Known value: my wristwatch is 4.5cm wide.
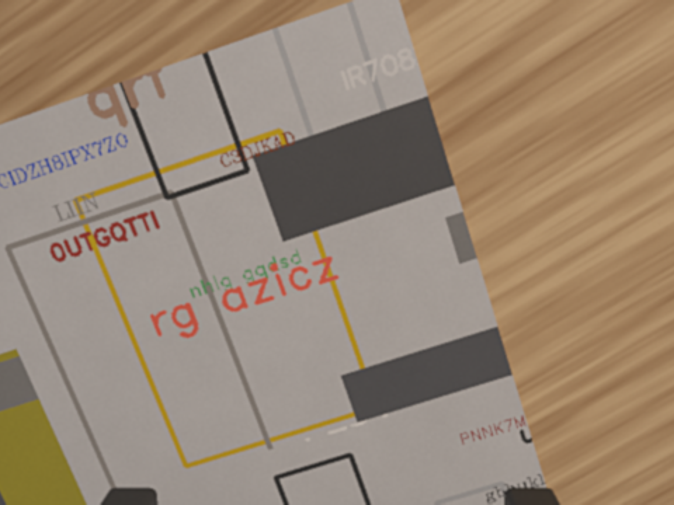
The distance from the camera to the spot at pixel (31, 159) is 13.9cm.
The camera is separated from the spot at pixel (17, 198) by 14cm.
